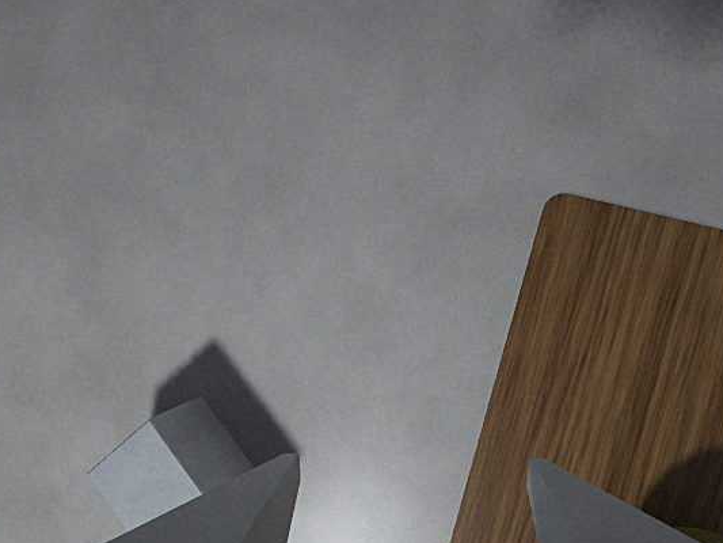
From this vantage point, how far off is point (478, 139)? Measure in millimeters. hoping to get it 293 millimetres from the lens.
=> It's roughly 254 millimetres from the lens.
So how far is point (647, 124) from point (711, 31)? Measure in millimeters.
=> 53 millimetres
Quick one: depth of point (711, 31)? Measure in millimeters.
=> It's about 225 millimetres away.
